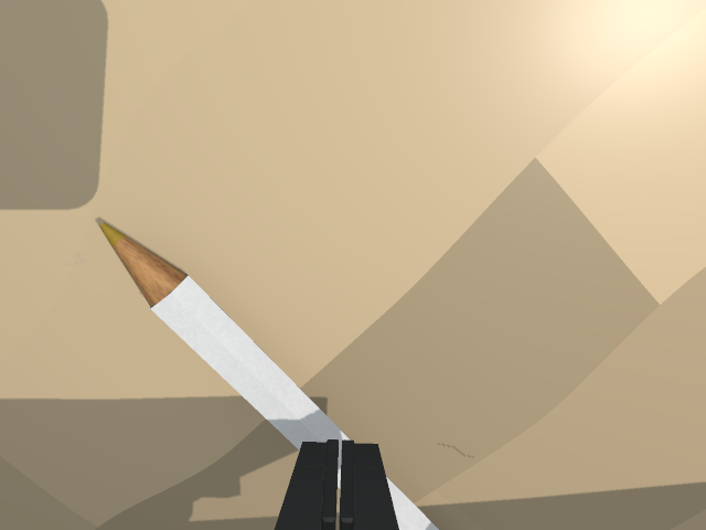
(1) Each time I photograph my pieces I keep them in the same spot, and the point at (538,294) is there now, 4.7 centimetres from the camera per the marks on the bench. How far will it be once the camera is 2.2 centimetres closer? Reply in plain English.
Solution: Going by the figure you gave, it's 2.5 centimetres.
